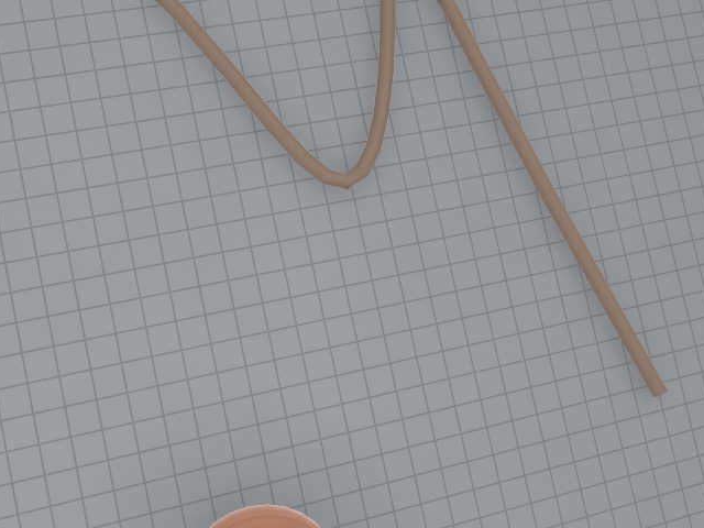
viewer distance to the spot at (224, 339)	26.4 centimeters.
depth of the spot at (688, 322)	30.3 centimeters.
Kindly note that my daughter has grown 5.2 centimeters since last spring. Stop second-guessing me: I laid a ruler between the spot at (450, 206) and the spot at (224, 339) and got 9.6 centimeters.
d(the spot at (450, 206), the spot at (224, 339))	9.6 centimeters.
